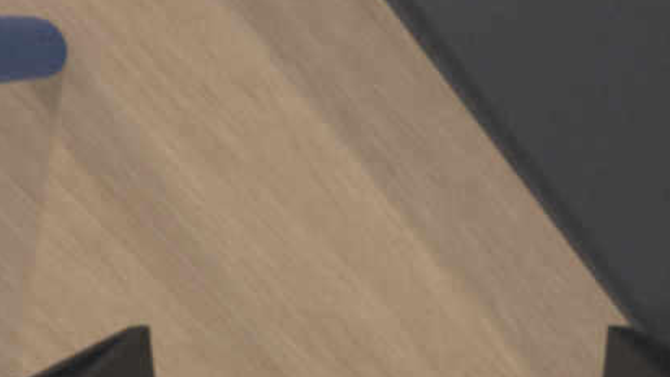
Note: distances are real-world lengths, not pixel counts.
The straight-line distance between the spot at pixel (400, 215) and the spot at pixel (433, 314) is 19 cm.
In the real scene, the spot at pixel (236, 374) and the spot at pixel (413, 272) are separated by 36.7 cm, point to point.
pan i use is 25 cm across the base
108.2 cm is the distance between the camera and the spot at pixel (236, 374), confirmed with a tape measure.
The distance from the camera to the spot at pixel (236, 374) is 108.2 cm.
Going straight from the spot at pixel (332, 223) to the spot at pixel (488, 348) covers 35.9 cm.
